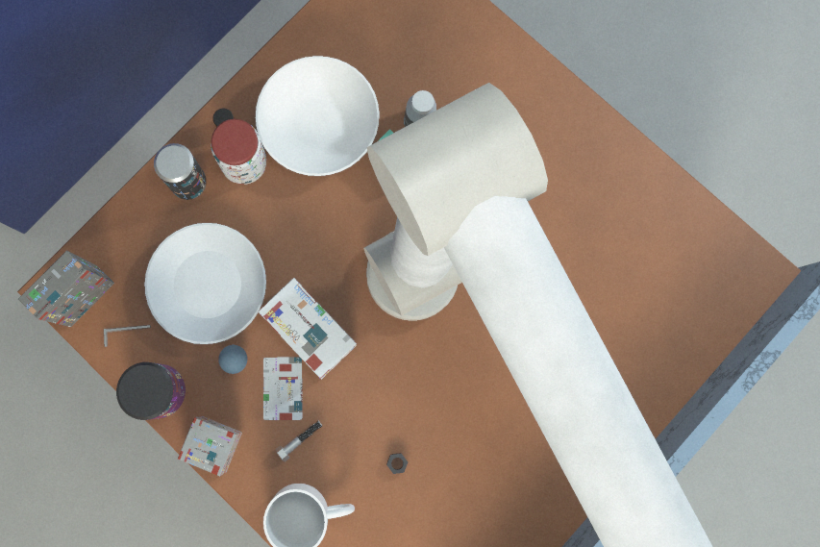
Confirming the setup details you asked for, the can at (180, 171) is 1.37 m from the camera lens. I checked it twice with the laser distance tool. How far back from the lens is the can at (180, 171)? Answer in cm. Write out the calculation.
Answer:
Depth ≈ 137.0 cm, as given
There's nothing to calculate: the depth is 137.0 cm.
